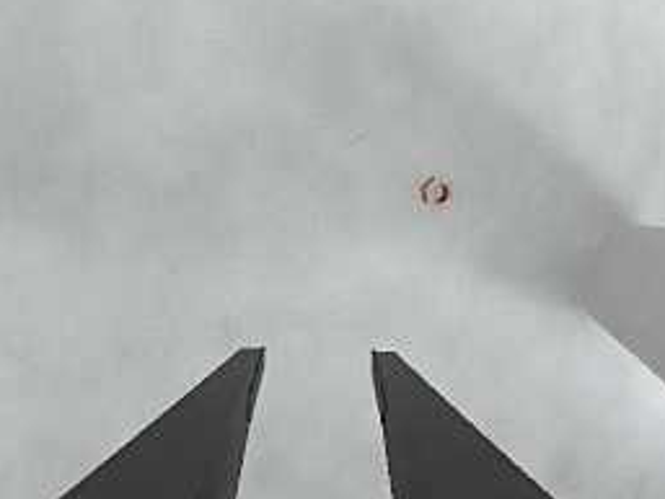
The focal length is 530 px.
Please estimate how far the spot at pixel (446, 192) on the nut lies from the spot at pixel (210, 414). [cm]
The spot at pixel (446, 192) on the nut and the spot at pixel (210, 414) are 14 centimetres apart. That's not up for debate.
14 centimetres
